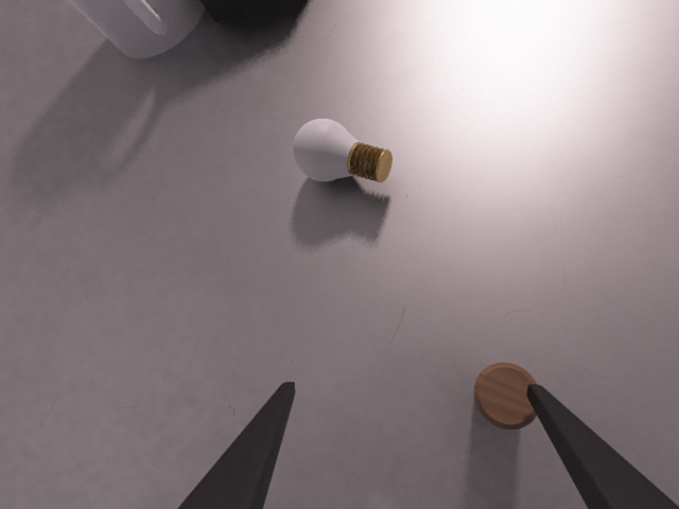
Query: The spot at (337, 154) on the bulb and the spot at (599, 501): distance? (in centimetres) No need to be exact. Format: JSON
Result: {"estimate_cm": 16}
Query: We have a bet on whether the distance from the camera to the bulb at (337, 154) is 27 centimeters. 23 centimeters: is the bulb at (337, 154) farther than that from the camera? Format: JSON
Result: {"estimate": false}
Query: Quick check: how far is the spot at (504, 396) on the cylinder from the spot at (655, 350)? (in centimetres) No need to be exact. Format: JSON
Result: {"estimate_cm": 8}
